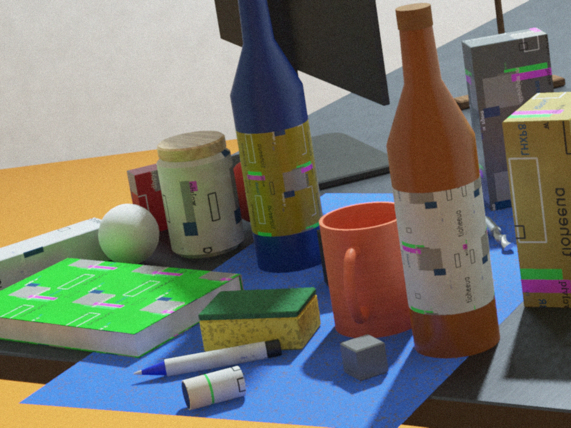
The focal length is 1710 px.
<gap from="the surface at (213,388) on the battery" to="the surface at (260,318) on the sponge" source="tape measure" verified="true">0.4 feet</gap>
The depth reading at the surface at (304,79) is 16.5 feet.
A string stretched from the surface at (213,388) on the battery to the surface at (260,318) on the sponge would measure 0.4 feet.
